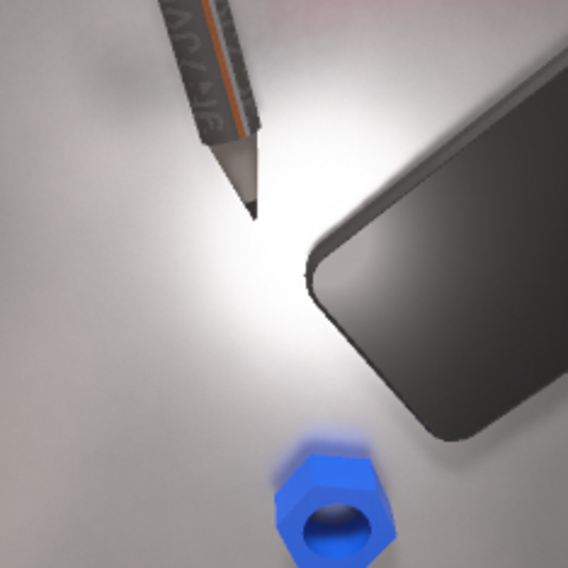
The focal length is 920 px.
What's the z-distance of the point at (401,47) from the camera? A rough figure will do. Roughly 0.23 meters.
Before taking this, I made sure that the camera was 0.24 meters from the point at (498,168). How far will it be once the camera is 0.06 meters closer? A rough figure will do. 0.18 meters.
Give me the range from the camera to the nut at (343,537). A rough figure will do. Roughly 0.28 meters.
